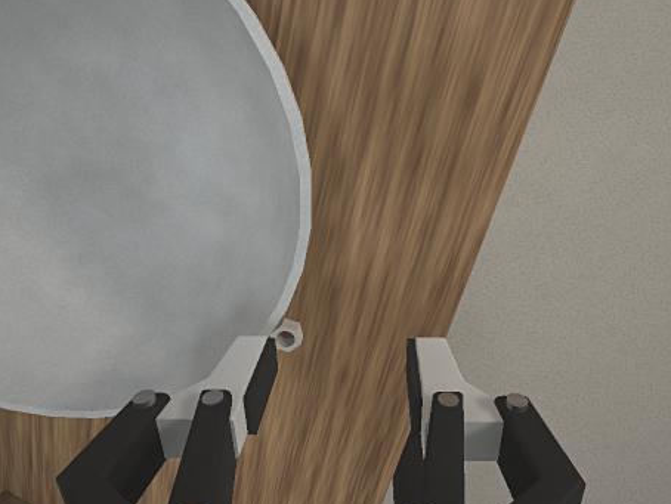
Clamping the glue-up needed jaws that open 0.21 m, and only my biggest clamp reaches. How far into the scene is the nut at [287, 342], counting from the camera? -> around 0.21 m
